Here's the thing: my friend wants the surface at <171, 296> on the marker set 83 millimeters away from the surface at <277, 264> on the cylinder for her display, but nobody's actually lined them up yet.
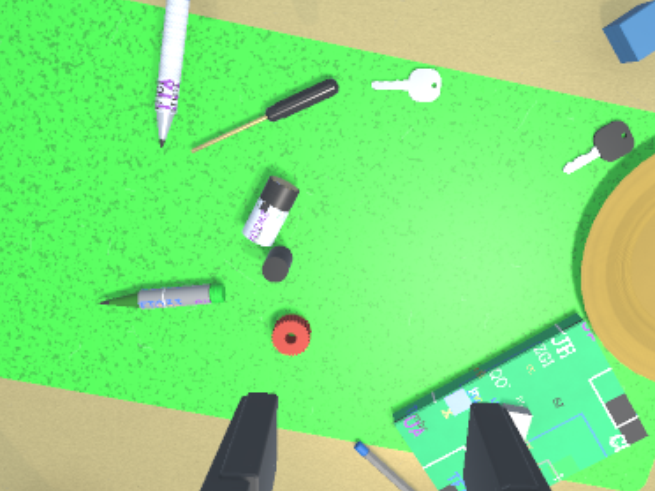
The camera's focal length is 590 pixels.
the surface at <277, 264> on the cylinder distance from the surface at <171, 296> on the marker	96 millimeters.
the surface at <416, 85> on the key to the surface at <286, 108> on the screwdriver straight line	100 millimeters.
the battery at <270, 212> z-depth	451 millimeters.
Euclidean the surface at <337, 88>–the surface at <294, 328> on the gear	193 millimeters.
